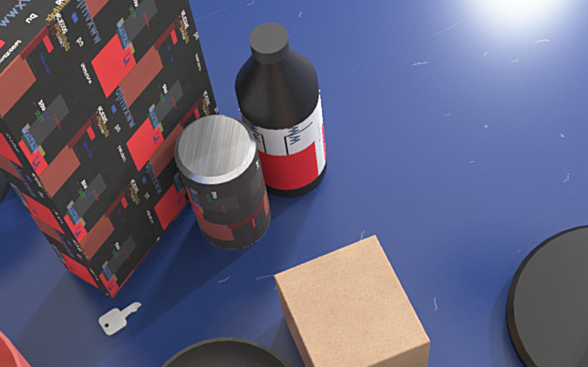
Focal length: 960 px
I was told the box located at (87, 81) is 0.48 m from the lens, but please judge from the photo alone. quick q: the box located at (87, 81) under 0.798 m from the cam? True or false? True
